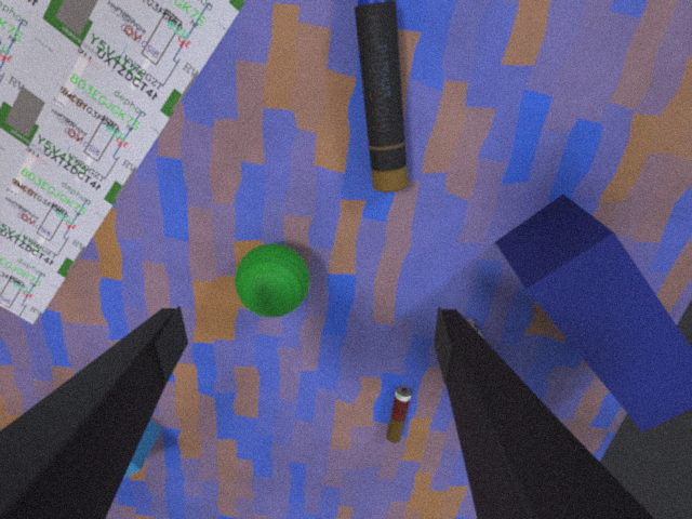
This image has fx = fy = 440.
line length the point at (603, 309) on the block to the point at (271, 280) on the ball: 15.7 cm
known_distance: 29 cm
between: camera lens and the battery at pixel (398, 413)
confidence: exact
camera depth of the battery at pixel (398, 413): 29 cm
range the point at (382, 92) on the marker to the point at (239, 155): 8 cm
